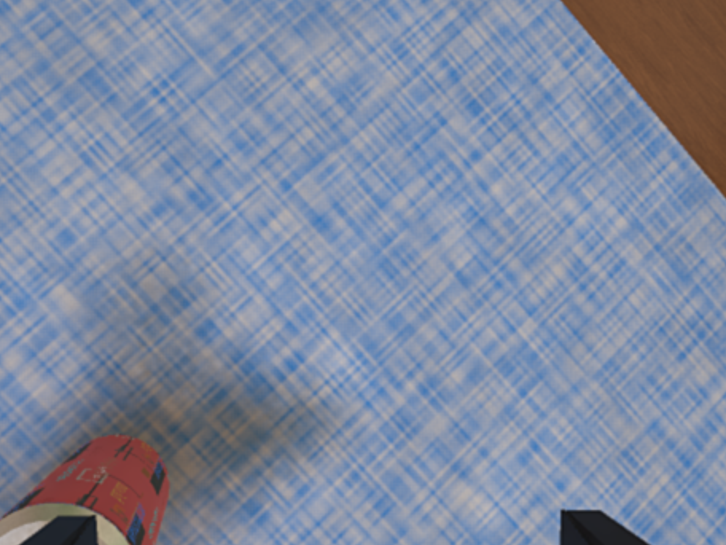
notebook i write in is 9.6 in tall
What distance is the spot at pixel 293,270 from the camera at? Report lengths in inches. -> I'd estimate 13.5 in.
